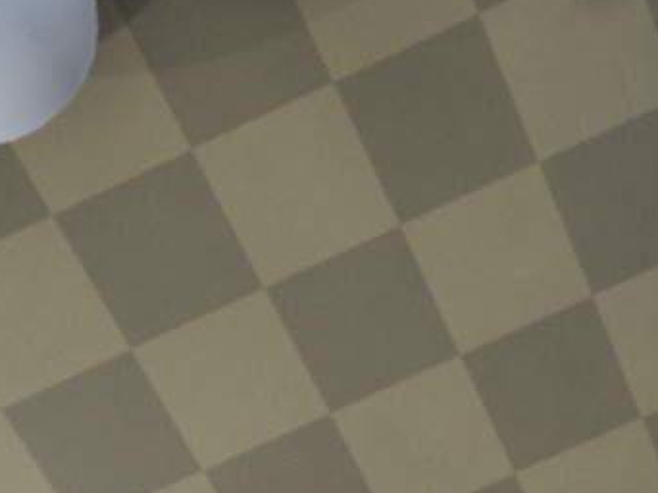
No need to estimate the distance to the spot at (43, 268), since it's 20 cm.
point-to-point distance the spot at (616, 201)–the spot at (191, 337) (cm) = 12
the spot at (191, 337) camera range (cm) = 20
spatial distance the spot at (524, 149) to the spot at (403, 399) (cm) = 7
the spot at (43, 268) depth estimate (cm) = 20
